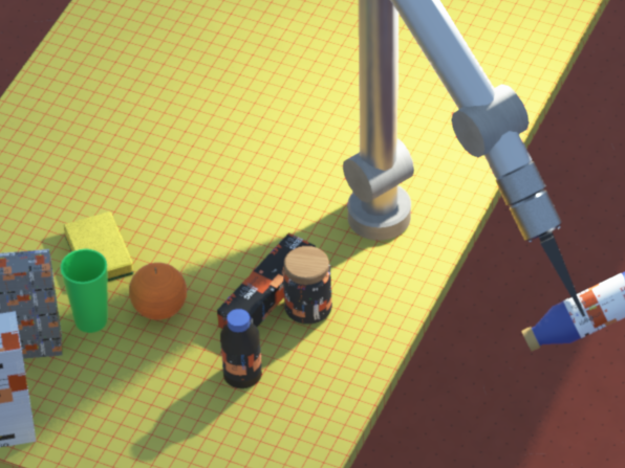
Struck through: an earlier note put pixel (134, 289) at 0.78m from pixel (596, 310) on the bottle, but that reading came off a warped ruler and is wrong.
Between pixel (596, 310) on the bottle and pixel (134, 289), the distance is 0.67m.
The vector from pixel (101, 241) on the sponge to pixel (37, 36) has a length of 1.6m.
